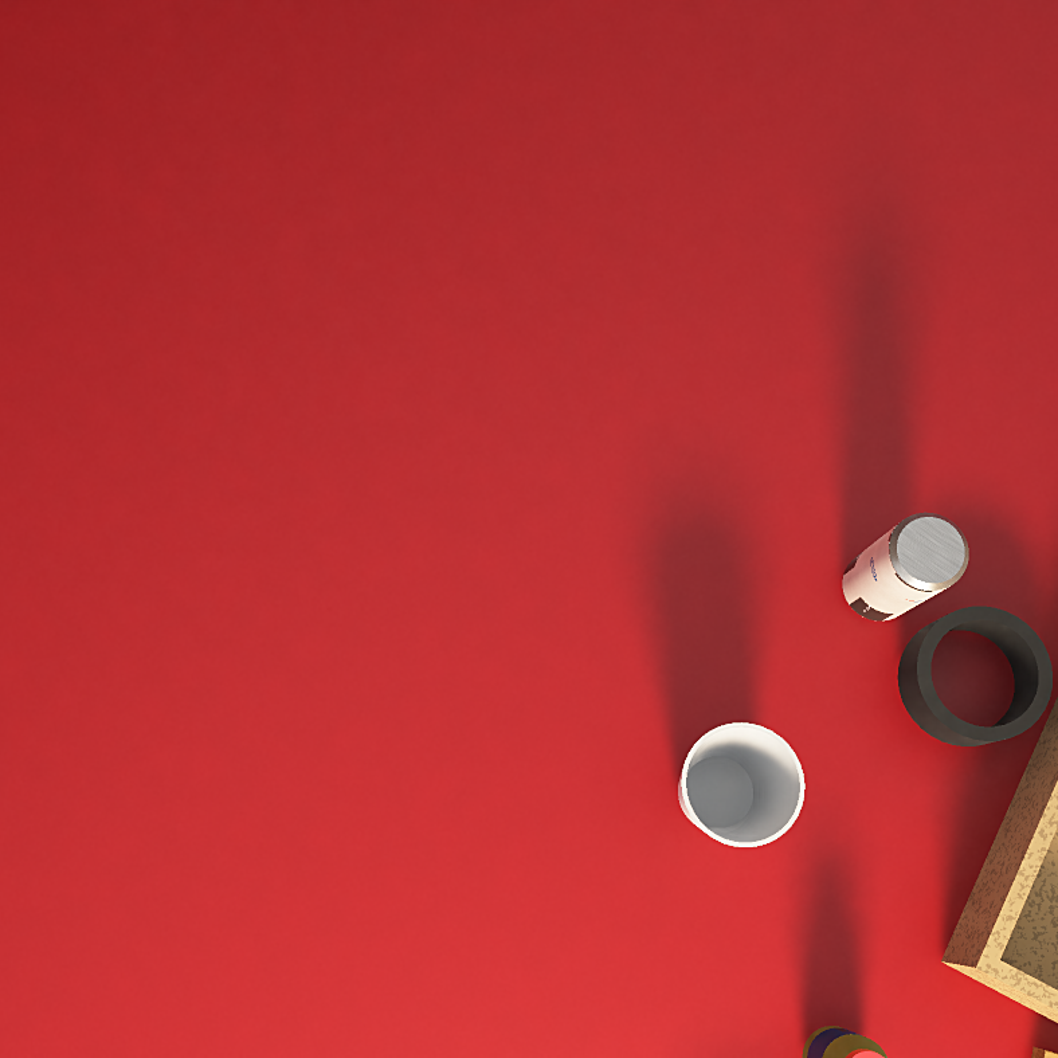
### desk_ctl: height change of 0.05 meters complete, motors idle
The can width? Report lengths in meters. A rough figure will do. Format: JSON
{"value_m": 0.05}

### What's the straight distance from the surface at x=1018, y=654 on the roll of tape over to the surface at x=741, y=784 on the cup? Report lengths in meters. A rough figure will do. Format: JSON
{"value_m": 0.22}

